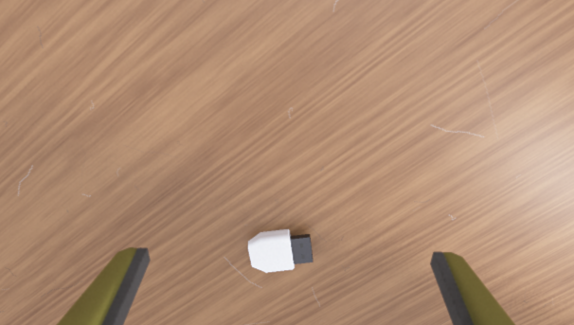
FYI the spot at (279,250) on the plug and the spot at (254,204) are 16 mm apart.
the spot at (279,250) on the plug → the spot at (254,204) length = 16 mm.
